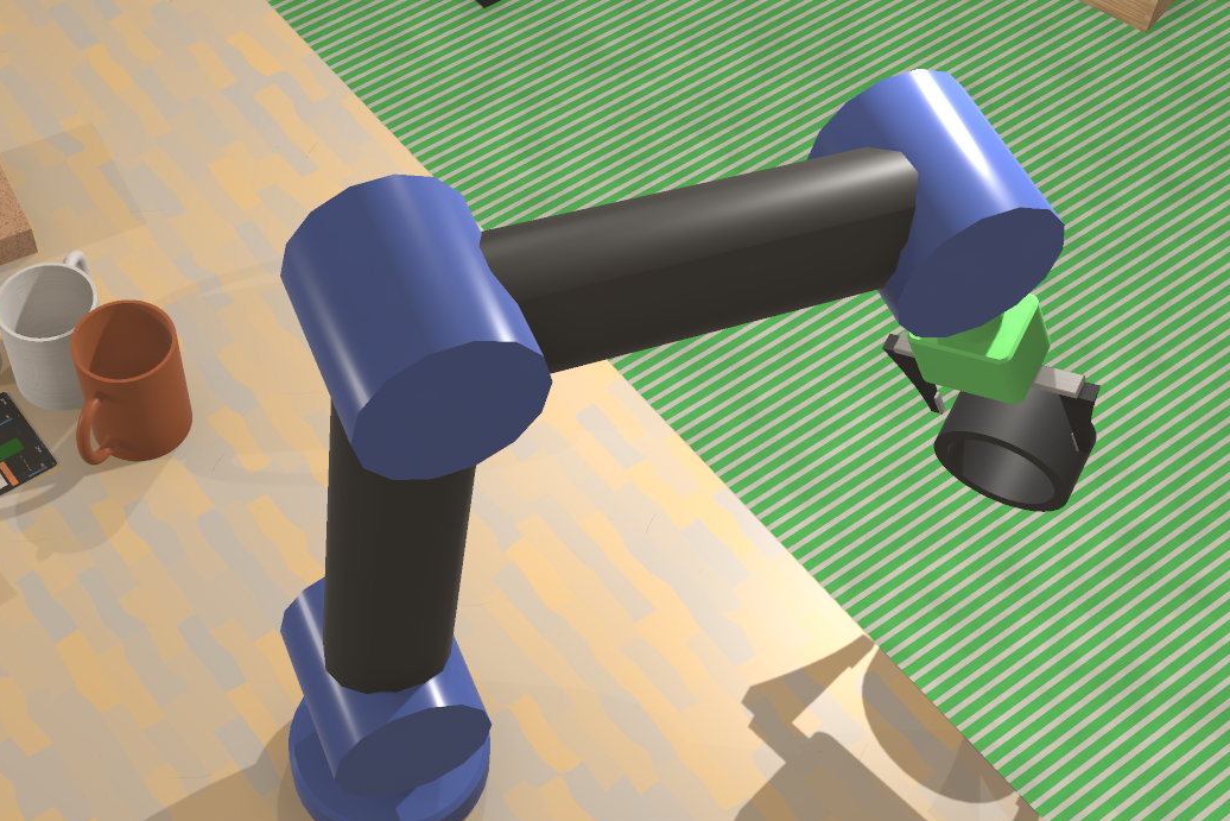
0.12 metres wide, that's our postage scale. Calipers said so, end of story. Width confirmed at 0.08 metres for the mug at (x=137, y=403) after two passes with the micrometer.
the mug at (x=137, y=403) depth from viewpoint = 1.5 metres
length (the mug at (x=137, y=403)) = 0.13 metres
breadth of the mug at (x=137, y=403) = 0.08 metres
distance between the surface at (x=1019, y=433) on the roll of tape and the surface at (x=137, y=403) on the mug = 0.66 metres
